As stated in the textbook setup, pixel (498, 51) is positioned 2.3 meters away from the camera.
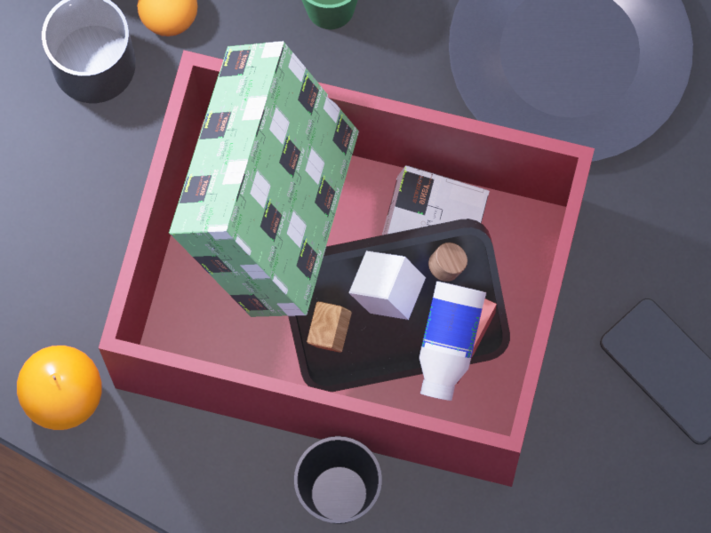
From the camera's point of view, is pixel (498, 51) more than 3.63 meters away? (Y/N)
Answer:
N
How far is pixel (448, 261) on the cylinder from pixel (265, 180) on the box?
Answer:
Roughly 0.17 meters
